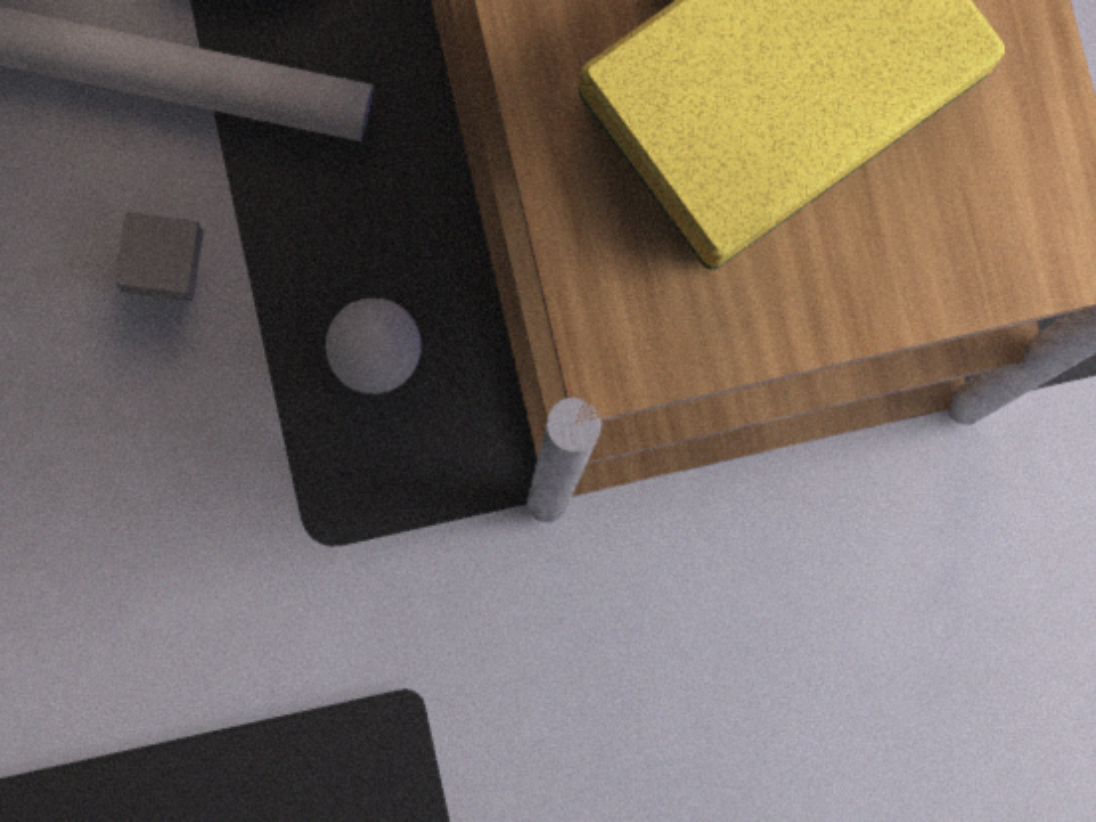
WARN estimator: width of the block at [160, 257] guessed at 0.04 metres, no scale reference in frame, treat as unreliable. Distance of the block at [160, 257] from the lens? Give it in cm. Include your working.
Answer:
Actual size ~ 3.2 cm
Edge pixels: (121, 251), (198, 262)
Size in pixels = sqrt((198 - 121)**2 + (262 - 251)**2) = 78 px
Focal length ~ 3290 px
Depth = focal length * actual size / size in pixels = 3290 * 3.2 / 78 = 135.0 cm
